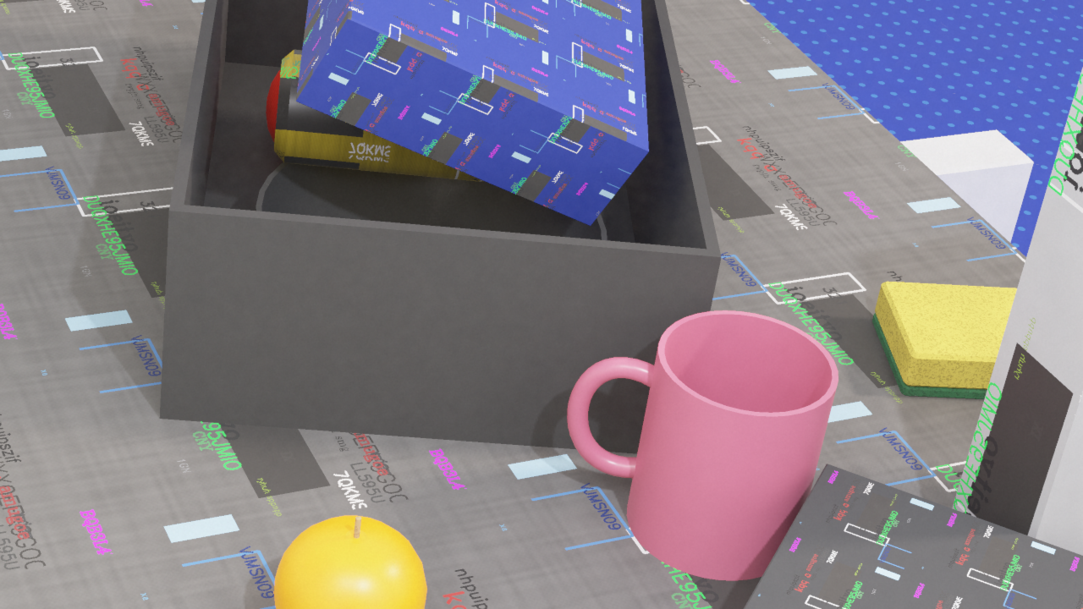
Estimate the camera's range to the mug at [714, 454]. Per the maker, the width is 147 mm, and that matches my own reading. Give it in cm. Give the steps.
Physical size ≈ 14.7 cm (given)
Edges: (567, 405), (815, 467)
Size in the image = sqrt((815 - 567)^2 + (467 - 405)^2) = 256 px
Focal length ≈ 2220 px
Distance from the camera = focal length * physical size / size in the image = 2220 * 14.7 / 256 = 127.5 cm
